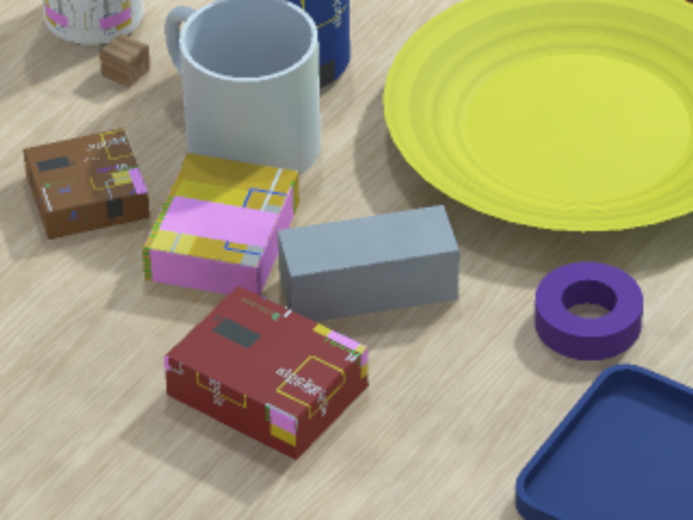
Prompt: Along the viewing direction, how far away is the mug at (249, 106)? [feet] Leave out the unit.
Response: 6

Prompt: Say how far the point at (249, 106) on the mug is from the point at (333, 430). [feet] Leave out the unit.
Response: 0.7

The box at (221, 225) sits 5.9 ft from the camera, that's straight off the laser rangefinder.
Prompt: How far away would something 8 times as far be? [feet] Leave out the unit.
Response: 47.2

